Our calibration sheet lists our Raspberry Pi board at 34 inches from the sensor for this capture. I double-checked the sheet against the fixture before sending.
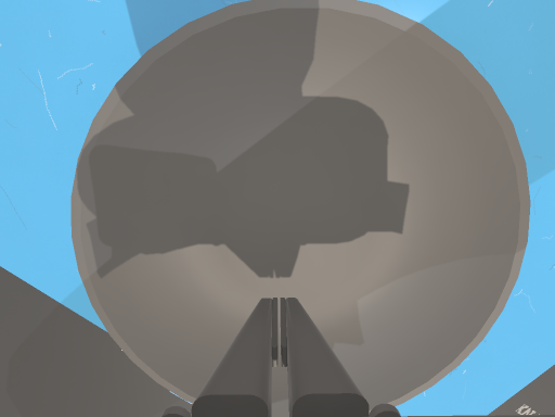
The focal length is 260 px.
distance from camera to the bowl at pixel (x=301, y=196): 4 inches
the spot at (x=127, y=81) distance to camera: 3 inches
